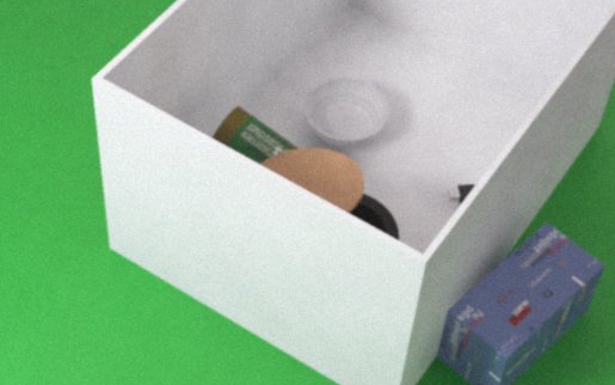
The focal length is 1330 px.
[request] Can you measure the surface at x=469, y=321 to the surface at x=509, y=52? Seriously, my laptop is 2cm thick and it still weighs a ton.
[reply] approximately 34.8cm
